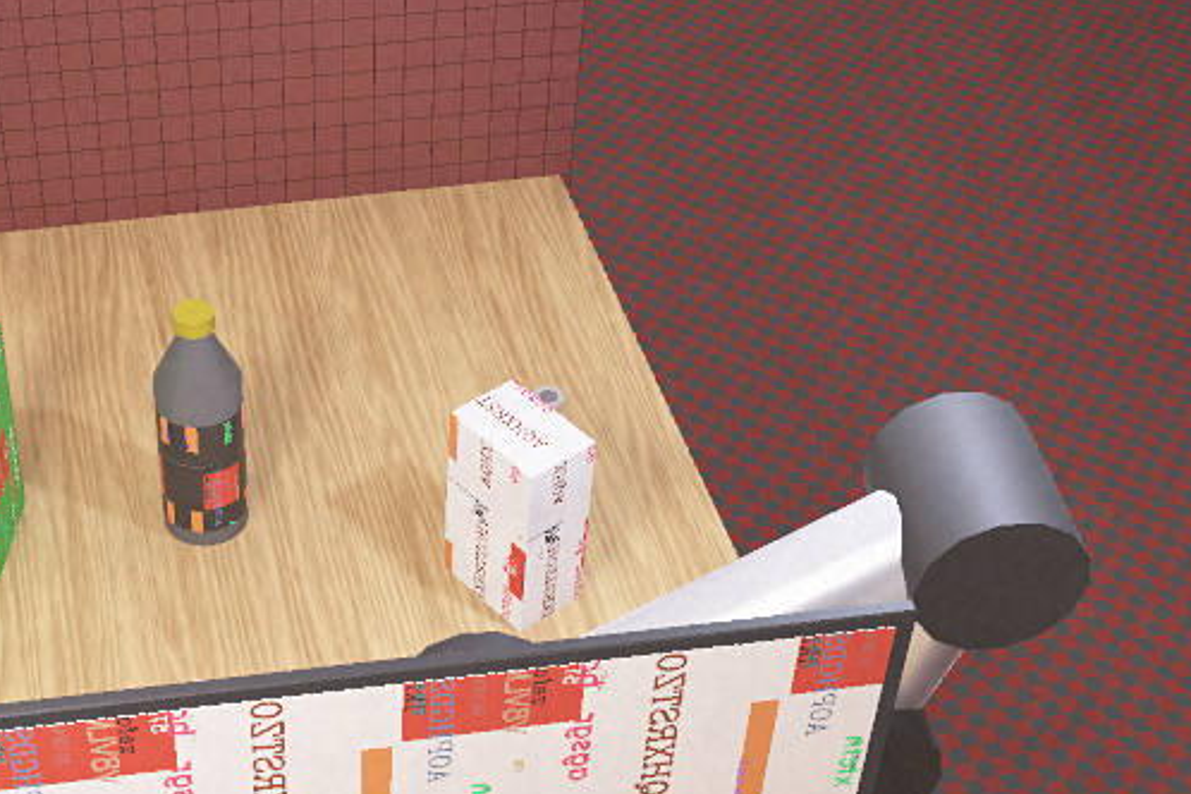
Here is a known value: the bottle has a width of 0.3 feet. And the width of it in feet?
0.3 feet.
